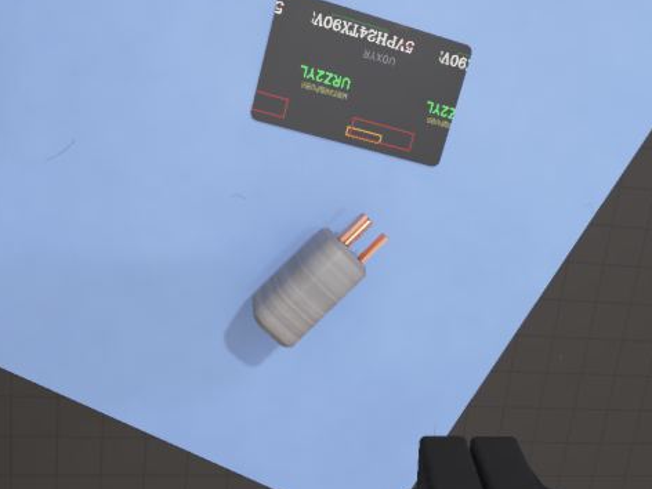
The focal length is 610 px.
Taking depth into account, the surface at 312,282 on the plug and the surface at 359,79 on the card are 8.8 centimeters apart.
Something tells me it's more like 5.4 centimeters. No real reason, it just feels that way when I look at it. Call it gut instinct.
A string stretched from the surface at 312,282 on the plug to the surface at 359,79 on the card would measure 8.8 centimeters.
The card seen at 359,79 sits 25.5 centimeters from the camera.
